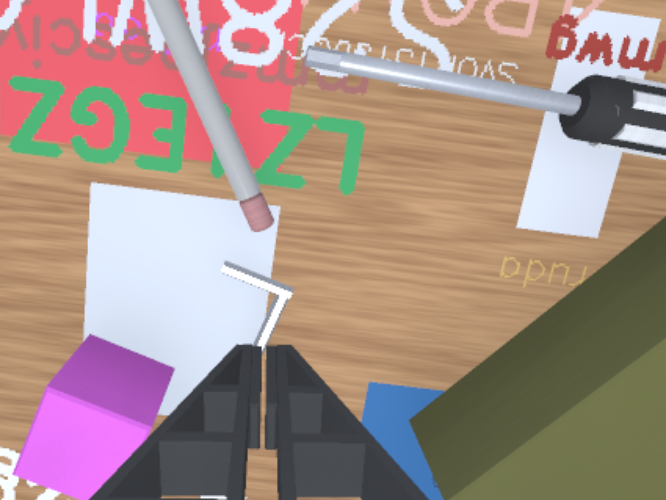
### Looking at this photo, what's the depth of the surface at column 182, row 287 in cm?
15 cm

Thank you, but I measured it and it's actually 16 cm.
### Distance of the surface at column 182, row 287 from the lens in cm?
16 cm

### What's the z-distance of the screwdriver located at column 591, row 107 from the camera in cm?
14.1 cm

